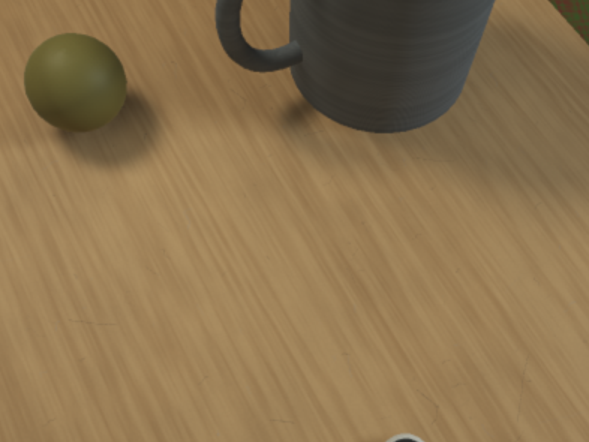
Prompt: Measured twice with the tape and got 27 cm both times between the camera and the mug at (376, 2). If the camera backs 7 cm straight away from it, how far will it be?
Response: 34 cm.

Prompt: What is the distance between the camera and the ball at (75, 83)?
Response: Roughly 30.6 cm.

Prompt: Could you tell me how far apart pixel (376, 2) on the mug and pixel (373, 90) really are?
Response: Roughly 5.2 cm.

